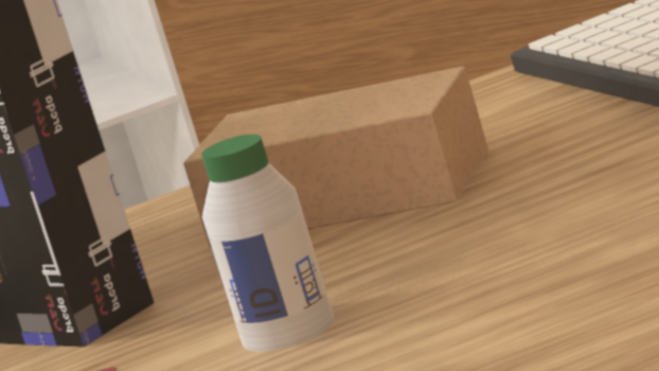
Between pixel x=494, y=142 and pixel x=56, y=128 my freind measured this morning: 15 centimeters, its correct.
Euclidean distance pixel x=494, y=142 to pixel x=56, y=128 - 15 centimeters
